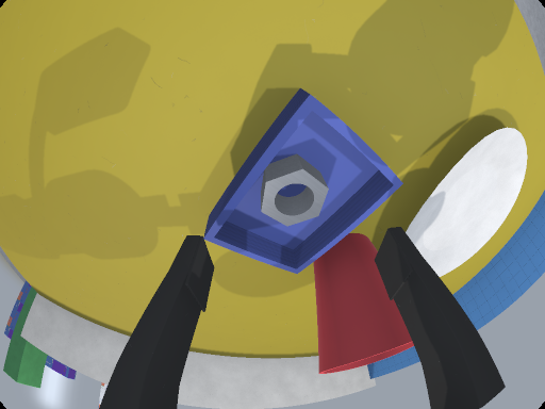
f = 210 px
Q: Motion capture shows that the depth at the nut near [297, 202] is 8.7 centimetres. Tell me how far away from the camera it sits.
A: 8.7 centimetres
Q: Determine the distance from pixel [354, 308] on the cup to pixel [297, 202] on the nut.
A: approximately 5.2 centimetres
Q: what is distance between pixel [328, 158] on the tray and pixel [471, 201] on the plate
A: approximately 12.4 centimetres
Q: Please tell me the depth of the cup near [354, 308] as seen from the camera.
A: approximately 7.6 centimetres
